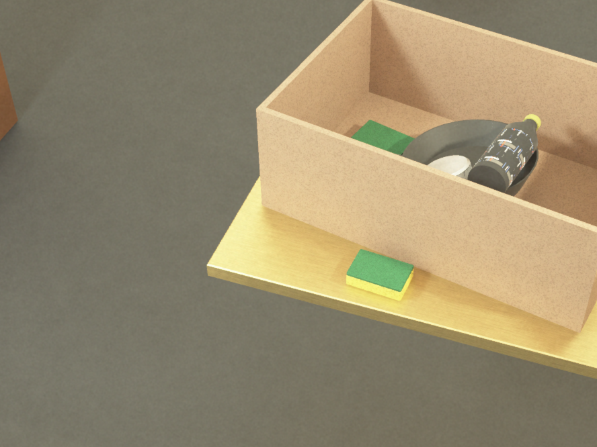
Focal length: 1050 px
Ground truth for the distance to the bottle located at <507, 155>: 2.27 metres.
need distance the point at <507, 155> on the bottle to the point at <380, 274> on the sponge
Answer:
0.38 metres
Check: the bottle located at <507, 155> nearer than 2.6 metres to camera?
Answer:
Yes
